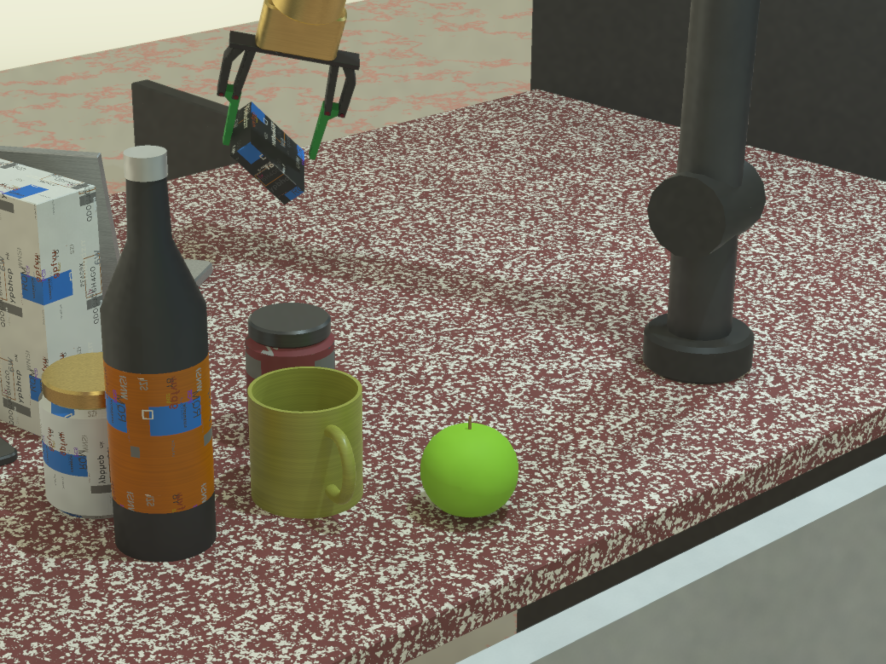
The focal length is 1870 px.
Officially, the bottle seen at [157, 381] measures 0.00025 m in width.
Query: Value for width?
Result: That 0.00025 m doesn't fit this picture. I'd estimate 0.07 m.
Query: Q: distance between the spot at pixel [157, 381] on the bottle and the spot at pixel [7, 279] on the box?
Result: 0.27 m
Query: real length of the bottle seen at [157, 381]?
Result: 0.31 m
